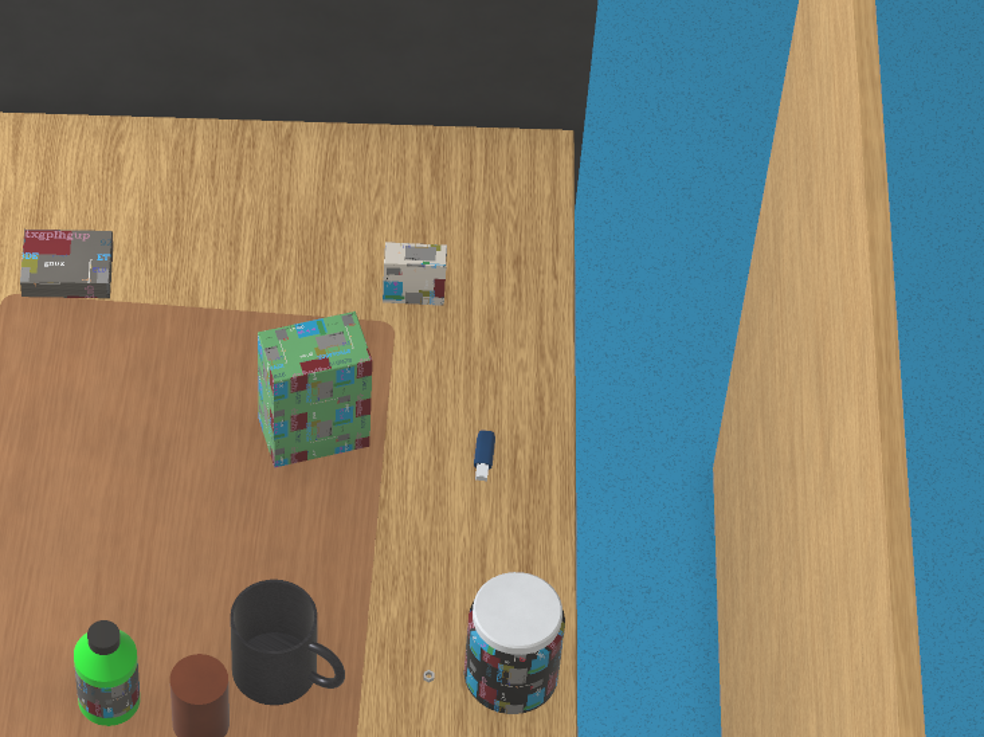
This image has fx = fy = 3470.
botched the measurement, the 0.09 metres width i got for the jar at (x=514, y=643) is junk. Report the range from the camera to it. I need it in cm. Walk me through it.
Physical span ≈ 8.8 cm
Opposite edges: (467, 637), (562, 648)
Span in pixels = √((562 − 467)² + (648 − 637)²) = 96 px
Distance = focal length × physical span ÷ span in pixels = 3470 × 8.8 ÷ 96 = 318.1 cm
